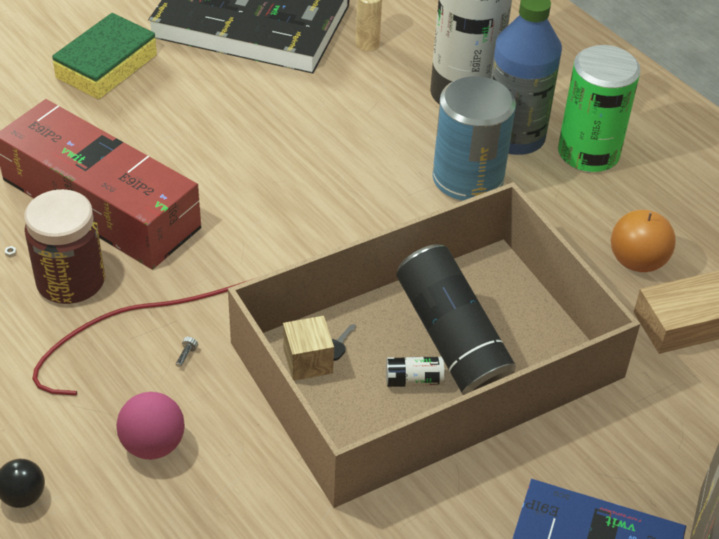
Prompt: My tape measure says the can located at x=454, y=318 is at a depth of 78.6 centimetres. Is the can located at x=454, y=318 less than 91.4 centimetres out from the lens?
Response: Yep.

